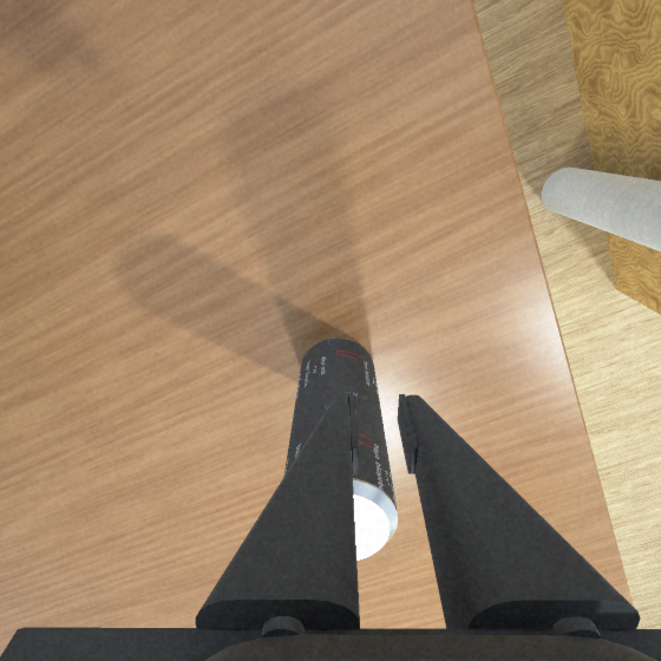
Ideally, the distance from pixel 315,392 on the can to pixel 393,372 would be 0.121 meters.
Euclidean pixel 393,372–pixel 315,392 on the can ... 0.089 meters
